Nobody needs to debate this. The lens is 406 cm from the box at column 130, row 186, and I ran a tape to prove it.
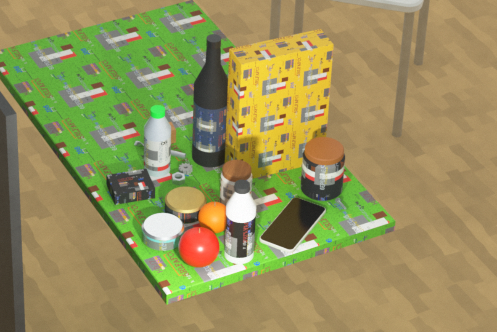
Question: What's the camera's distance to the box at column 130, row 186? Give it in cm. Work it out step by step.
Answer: Depth = 406.0 cm (your figure)
No estimate is needed, so the answer is 406.0 cm.
